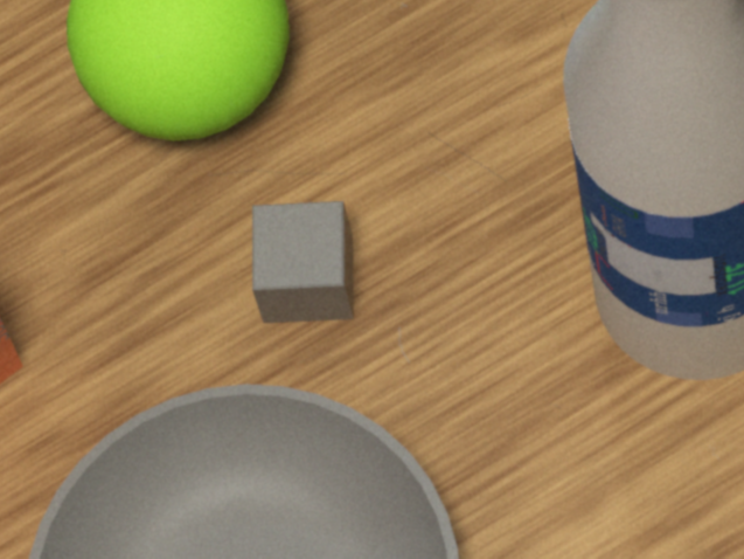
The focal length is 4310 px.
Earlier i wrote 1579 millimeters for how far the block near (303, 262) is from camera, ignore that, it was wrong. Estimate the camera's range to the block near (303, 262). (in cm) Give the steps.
Actual span ~ 2.8 cm
Edges: (253, 263), (352, 261)
Span in the image = sqrt((352 - 253)**2 + (263 - 261)**2) = 99 px
Depth = focal length * actual span / span in the image = 4310 * 2.8 / 99 = 121.9 cm
